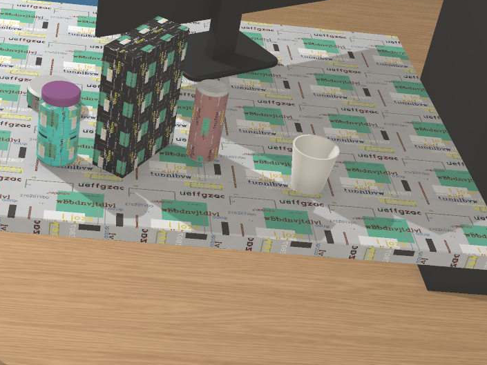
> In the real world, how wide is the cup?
0.06 metres
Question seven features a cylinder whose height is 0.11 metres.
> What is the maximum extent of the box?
0.25 metres
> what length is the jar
0.14 metres
